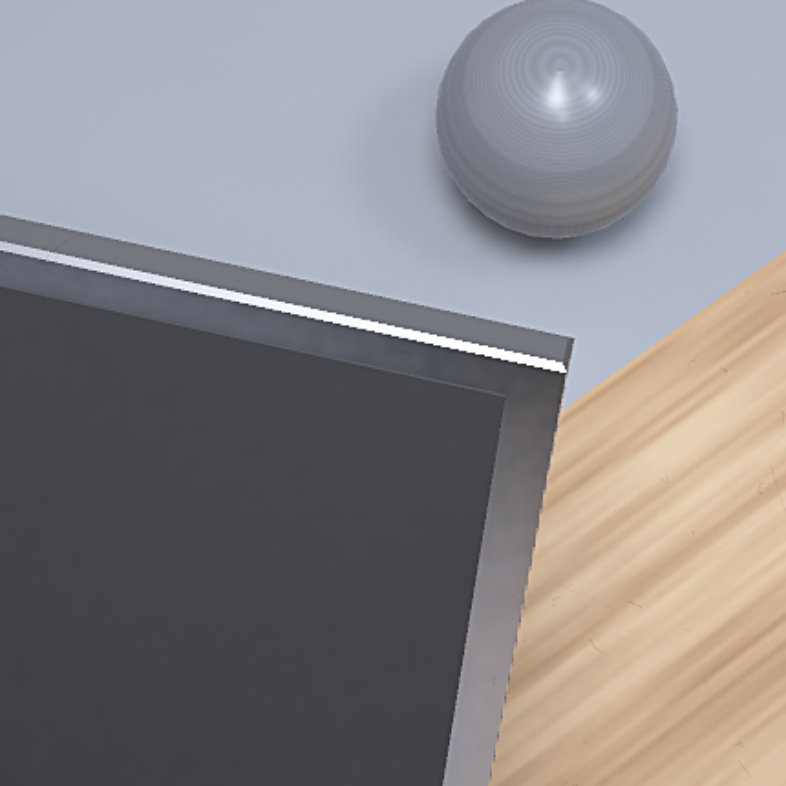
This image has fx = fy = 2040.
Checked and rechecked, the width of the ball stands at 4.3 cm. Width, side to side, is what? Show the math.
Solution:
Physical size = 4.3 cm (as stated)
Answer: 4.3 cm
